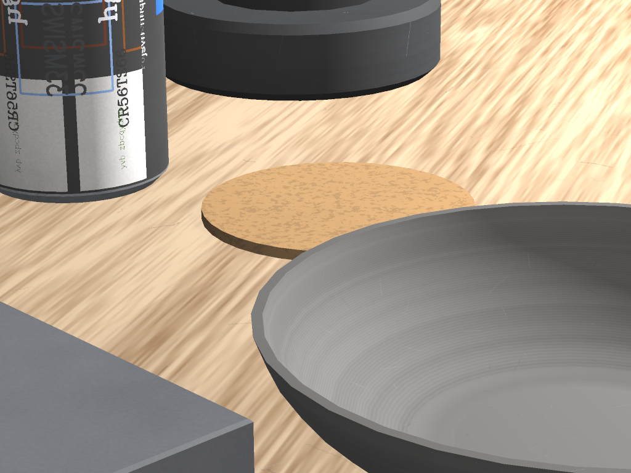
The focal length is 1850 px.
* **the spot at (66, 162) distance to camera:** 68.8 cm
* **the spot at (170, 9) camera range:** 84.7 cm
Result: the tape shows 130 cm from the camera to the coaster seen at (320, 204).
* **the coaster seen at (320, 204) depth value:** 130 cm
